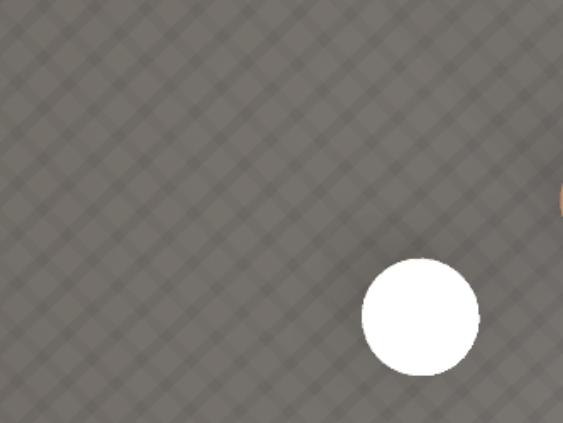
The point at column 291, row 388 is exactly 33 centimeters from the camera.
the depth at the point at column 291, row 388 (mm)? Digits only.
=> 330
